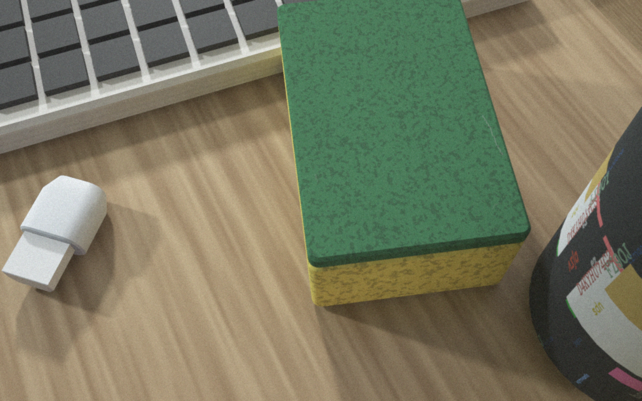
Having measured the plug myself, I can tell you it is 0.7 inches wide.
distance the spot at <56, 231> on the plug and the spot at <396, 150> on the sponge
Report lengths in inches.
I get 3.5 inches.
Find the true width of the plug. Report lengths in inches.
It's 0.7 inches.
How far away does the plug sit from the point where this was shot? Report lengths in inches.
It's 6.6 inches away.
